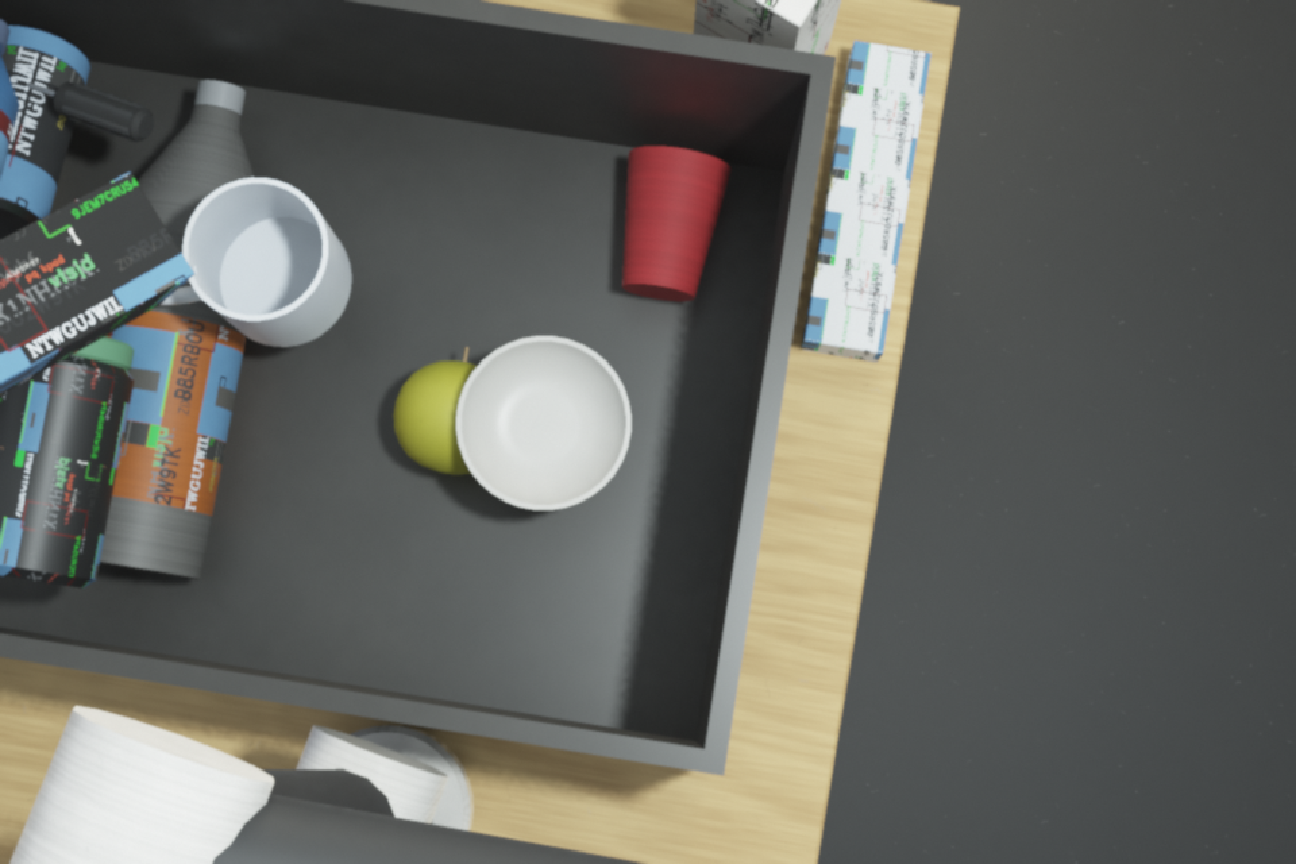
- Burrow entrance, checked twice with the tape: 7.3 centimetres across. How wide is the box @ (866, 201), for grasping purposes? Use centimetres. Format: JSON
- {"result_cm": 5.1}
